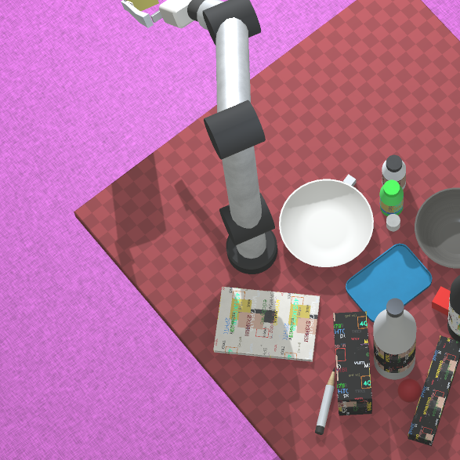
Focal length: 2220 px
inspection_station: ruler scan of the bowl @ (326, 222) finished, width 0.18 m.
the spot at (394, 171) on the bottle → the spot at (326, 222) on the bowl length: 0.17 m
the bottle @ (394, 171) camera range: 4.21 m
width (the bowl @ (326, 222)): 0.18 m
